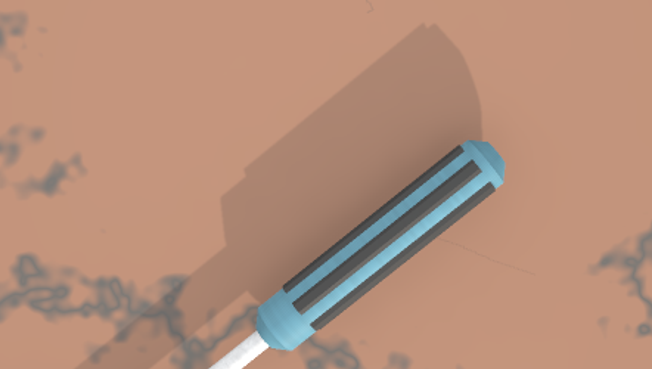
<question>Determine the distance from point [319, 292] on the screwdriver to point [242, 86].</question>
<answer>It's about 4.5 cm.</answer>
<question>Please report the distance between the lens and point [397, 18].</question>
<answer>Roughly 22 cm from the viewpoint.</answer>
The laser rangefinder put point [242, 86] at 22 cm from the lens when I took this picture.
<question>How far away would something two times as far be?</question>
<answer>That comes to 44 cm.</answer>
